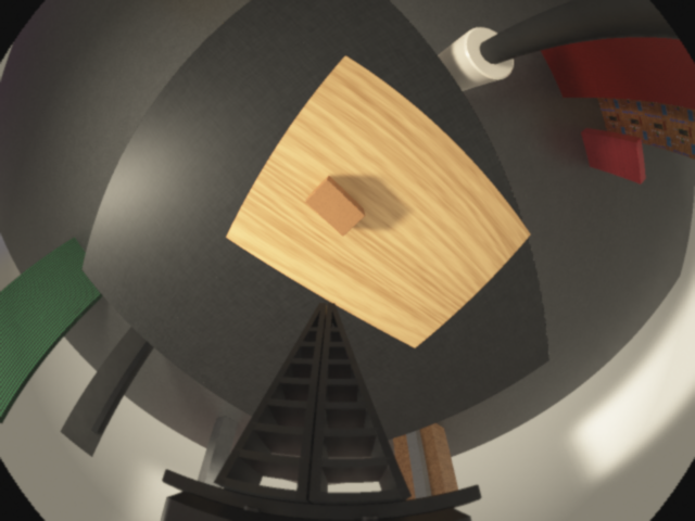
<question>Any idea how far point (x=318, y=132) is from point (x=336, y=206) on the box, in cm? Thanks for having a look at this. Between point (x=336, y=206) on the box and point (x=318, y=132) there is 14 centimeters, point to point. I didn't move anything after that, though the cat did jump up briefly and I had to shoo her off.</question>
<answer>14 centimeters</answer>
